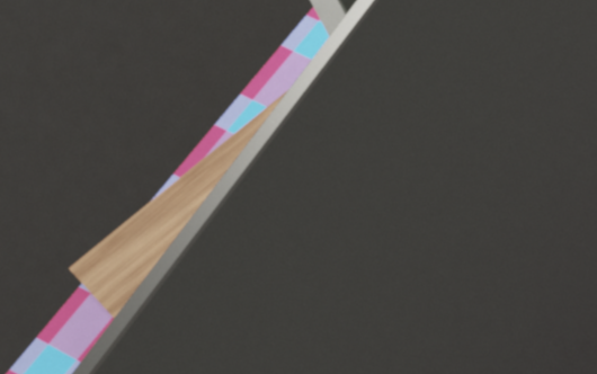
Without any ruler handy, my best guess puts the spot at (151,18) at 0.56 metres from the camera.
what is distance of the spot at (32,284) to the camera The depth of the spot at (32,284) is 2.58 metres.
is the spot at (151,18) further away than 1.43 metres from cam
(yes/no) Yes.
